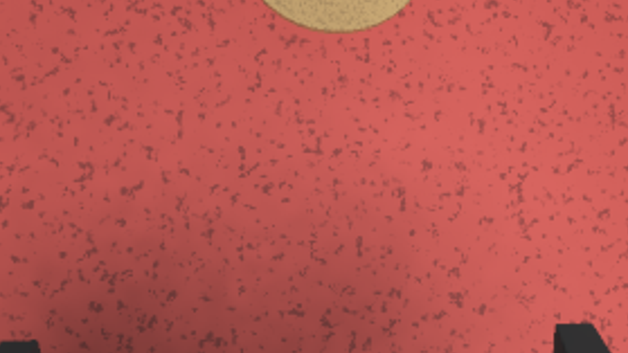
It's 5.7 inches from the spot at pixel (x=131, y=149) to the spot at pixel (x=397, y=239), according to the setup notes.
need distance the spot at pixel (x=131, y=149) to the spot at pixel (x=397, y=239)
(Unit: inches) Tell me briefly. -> It comes to 5.7 inches.
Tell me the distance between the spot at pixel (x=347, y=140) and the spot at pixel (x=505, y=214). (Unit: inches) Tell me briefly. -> I get 3.7 inches.
